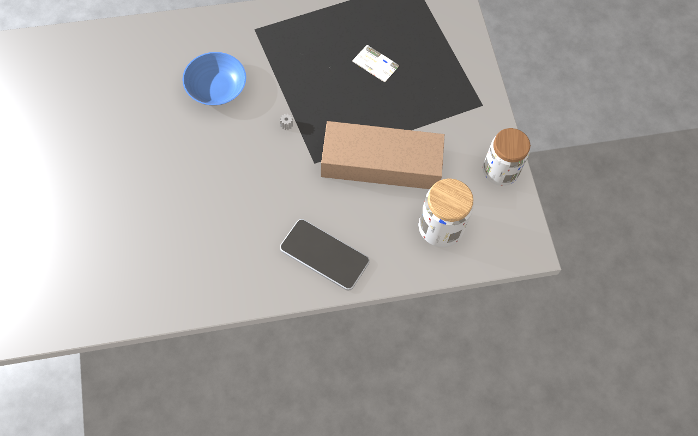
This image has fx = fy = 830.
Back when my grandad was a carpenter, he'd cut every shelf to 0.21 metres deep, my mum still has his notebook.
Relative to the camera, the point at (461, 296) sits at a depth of 2.2 metres.
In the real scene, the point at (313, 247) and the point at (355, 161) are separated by 0.18 metres, point to point.
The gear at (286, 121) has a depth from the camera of 1.67 metres.
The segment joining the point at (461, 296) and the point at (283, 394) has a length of 0.53 metres.
